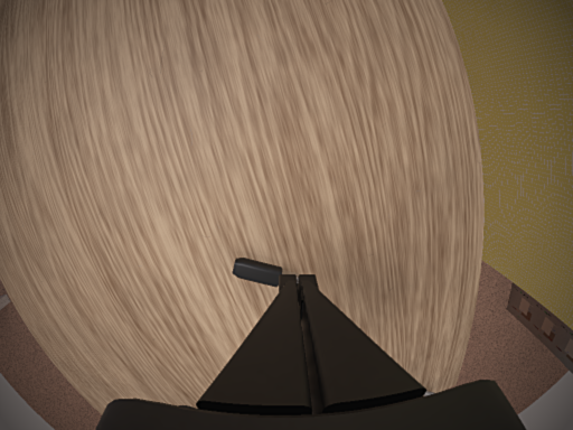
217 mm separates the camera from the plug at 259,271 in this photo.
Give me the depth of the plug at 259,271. 217 mm.
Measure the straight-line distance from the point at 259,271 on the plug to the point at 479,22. 683 mm
